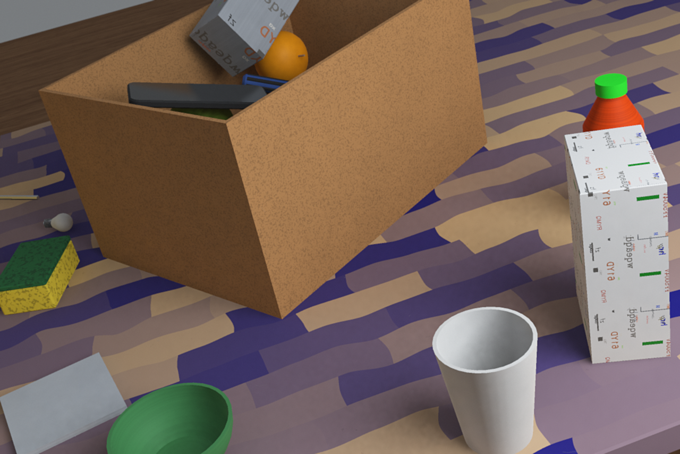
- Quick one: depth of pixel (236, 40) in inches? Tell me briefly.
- The depth of pixel (236, 40) is 43.2 inches.
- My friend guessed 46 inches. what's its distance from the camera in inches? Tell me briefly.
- Pixel (236, 40) is at a depth of 43.2 inches.
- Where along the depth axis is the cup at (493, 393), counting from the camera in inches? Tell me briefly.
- The cup at (493, 393) sits 26.3 inches from the camera.
